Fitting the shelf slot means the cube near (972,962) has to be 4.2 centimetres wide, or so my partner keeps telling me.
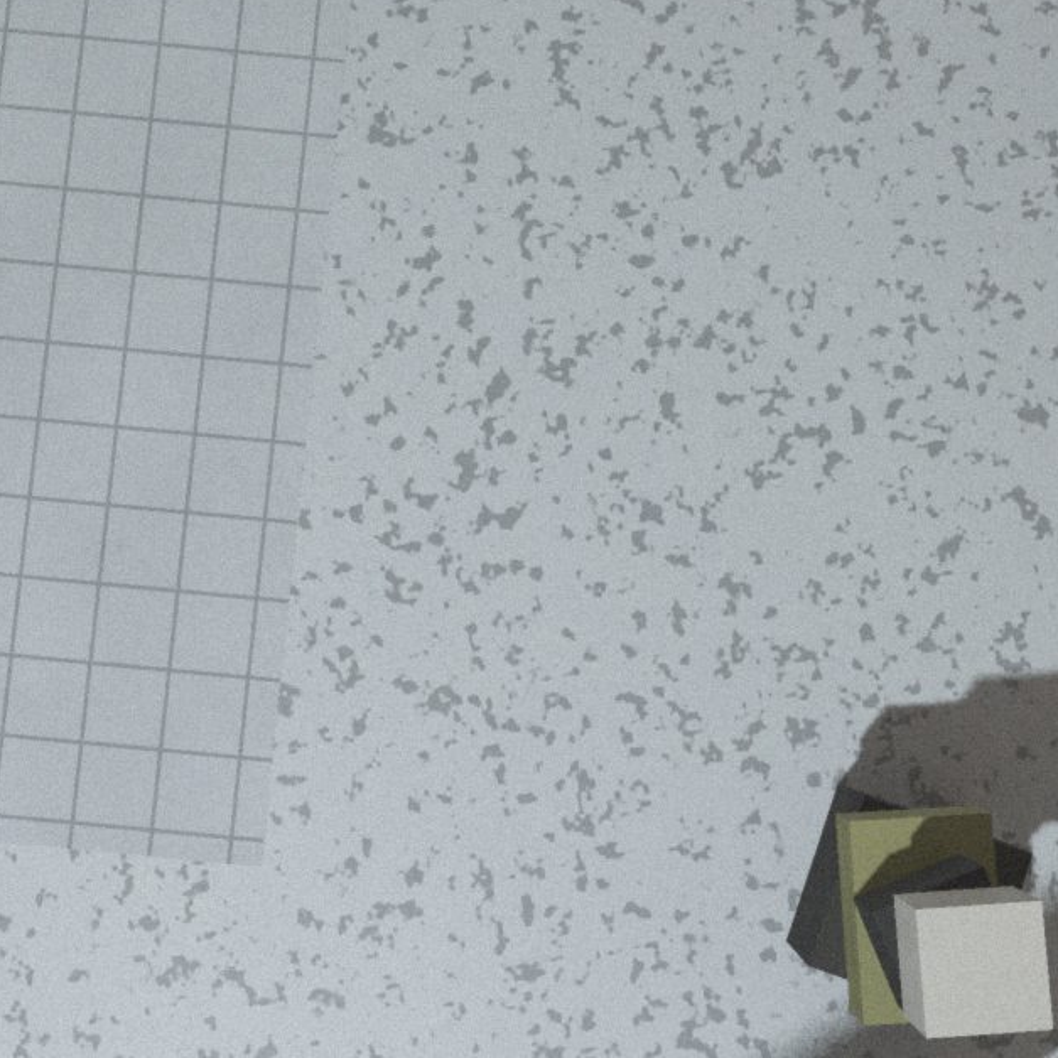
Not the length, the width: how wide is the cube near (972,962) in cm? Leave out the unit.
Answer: 3.9
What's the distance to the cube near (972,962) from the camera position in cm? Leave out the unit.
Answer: 56.5
